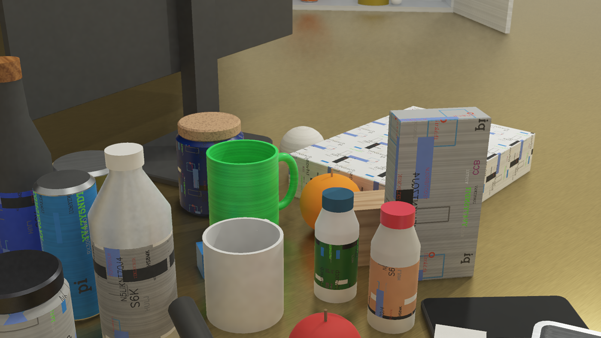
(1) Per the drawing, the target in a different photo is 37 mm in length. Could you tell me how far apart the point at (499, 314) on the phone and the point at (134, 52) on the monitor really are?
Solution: 543 mm.
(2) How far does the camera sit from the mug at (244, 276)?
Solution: 585 mm.
